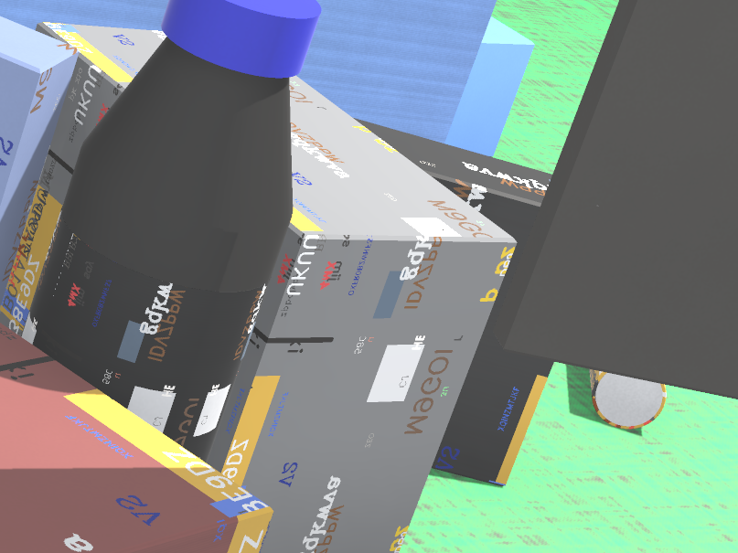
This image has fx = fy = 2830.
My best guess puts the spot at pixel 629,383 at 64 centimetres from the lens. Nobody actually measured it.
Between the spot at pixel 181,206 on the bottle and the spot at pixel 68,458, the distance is 5.8 centimetres.
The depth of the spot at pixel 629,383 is 80.1 centimetres.
